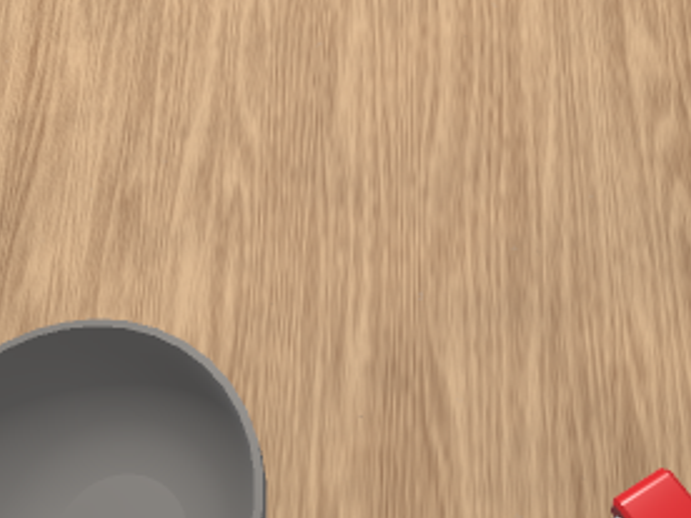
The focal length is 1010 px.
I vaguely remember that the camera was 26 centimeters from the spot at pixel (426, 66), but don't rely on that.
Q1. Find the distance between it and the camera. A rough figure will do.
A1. 47 centimeters

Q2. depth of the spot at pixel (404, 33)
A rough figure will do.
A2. 49 centimeters

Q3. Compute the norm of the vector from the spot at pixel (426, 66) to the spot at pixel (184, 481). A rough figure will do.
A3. 22 centimeters

